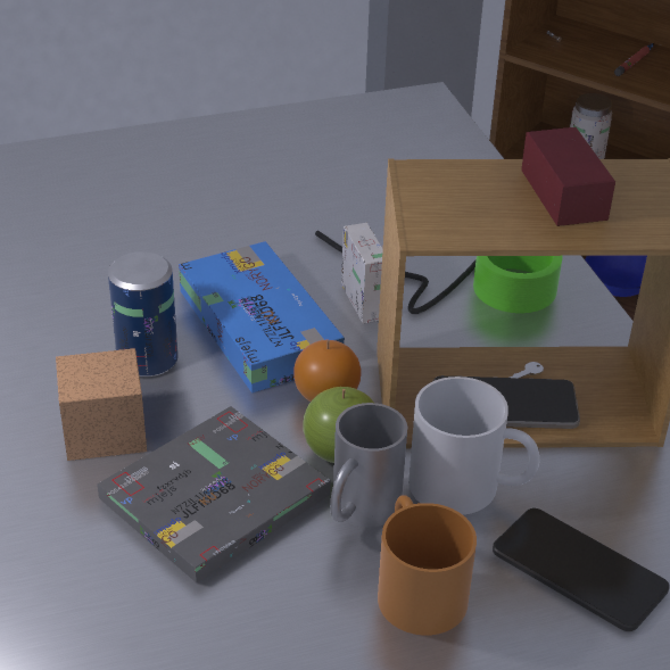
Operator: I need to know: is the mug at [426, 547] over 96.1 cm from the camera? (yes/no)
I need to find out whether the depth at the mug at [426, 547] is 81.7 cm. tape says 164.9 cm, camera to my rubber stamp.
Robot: yes
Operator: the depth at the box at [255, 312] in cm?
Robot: The box at [255, 312] has a depth from the camera of 148.3 cm.
